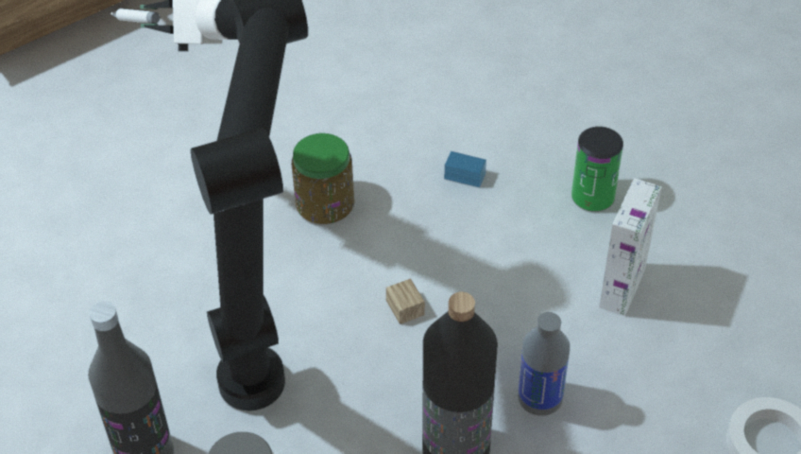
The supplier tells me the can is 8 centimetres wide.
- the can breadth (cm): 8
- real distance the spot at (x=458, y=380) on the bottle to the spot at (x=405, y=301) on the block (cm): 43
